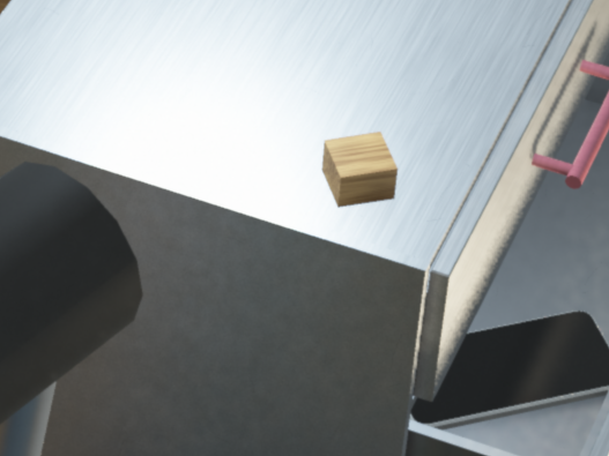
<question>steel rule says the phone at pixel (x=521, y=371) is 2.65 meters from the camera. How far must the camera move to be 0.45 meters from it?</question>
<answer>2.2 meters</answer>
